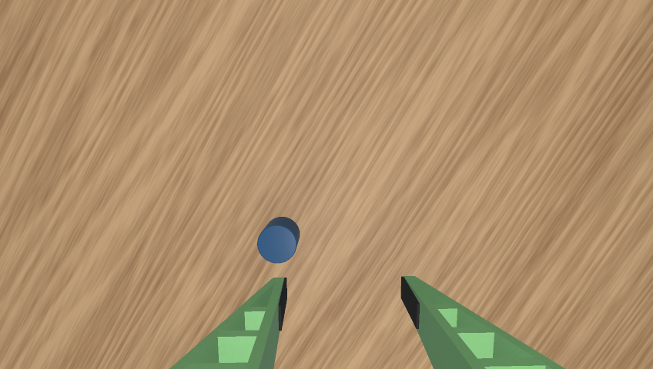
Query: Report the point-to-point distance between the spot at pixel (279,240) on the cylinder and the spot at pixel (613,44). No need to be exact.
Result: Estimated: 0.23 meters.
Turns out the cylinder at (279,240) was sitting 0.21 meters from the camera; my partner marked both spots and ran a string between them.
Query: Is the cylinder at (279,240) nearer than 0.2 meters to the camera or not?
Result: nope
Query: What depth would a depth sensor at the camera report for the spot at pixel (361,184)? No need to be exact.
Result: 0.23 meters.
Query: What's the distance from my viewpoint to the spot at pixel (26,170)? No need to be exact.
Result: Depth: 0.23 meters.
